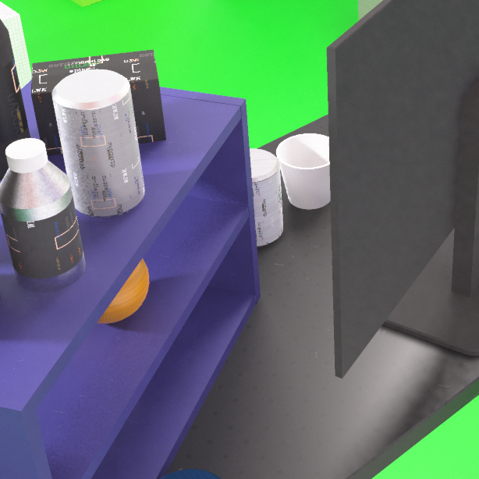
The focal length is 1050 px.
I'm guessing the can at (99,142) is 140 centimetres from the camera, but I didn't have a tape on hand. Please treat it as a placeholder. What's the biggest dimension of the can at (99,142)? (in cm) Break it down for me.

Distance ≈ 93.6 cm
Edge pixels: (87, 70), (111, 216)
Apparent size = sqrt((111 - 87)^2 + (216 - 70)^2) = 148 px
Real size = distance * apparent size / focal length = 93.6 * 148 / 1050 = 13.2 cm
